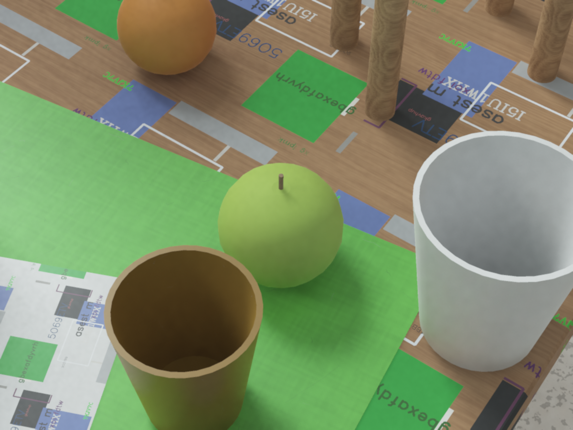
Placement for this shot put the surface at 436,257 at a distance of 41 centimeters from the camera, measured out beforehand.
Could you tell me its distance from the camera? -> Depth: 41 centimeters.
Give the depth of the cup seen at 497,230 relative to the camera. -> Depth: 47.6 centimeters.
